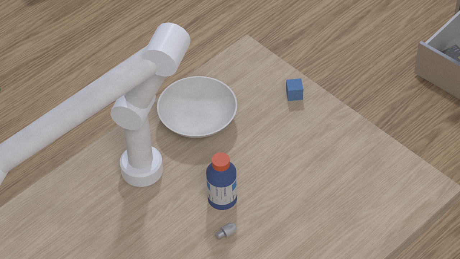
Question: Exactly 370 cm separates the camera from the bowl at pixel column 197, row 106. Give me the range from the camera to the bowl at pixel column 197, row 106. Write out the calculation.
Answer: Distance from the camera = 370.0 cm (from the question)
Answer: 370.0 cm
